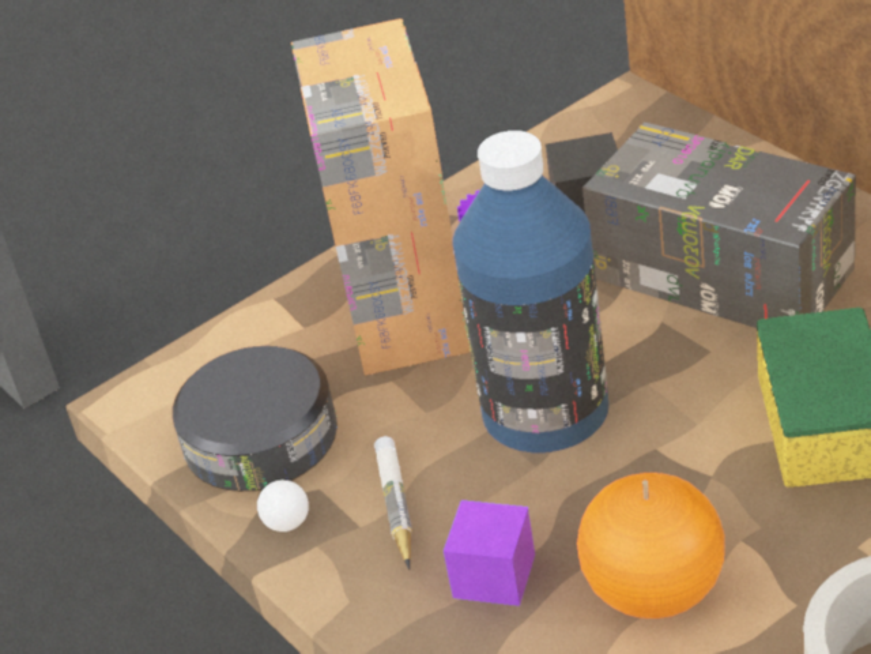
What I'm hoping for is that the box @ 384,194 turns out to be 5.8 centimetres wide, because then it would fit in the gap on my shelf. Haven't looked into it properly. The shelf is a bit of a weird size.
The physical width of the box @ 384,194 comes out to 6.1 centimetres.
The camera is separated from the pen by 91.4 centimetres.
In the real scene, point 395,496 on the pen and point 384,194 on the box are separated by 15.6 centimetres, point to point.
